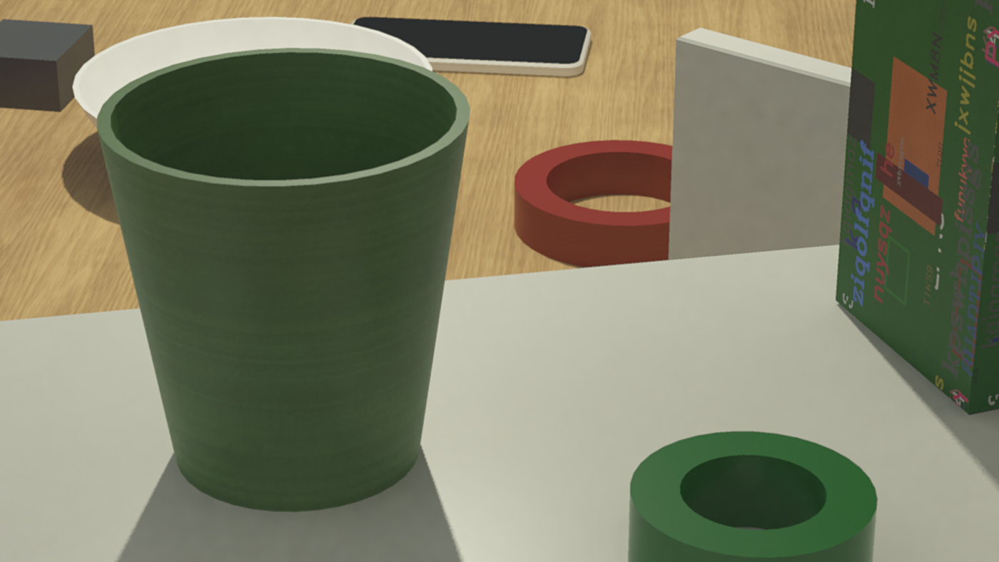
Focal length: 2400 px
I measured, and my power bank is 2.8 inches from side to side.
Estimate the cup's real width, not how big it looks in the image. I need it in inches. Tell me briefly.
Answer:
The width across the cup works out to 2.8 inches.
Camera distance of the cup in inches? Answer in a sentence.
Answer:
The distance between the lens and the cup is 20.3 inches.
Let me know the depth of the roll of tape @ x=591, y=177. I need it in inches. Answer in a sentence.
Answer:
The roll of tape @ x=591, y=177 has a depth from the camera of 48.7 inches.
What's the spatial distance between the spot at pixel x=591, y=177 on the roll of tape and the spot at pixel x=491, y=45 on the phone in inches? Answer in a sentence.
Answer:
The 3D distance between the spot at pixel x=591, y=177 on the roll of tape and the spot at pixel x=491, y=45 on the phone comes to 8.3 inches.
